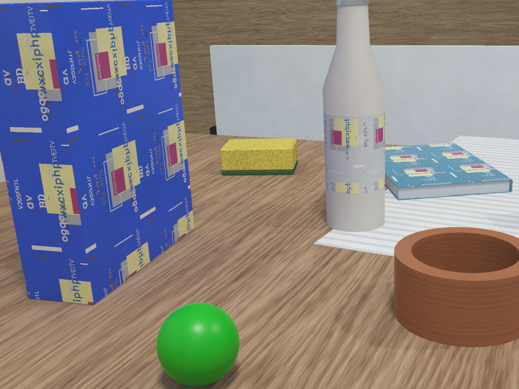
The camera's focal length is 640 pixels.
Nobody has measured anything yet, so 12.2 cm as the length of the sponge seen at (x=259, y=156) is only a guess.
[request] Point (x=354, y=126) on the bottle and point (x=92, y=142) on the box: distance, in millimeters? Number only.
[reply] 235
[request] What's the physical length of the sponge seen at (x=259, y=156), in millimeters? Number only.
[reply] 100
